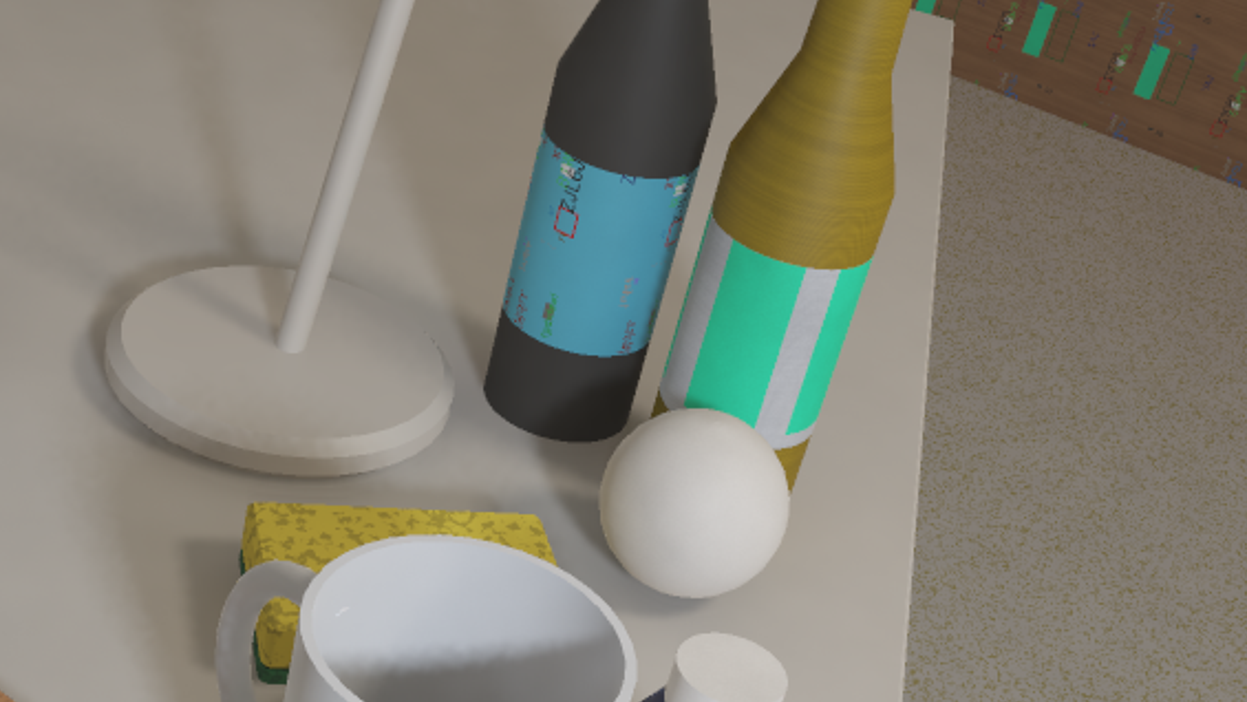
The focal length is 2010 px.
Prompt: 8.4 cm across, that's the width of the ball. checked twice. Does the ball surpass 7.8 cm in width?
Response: yes

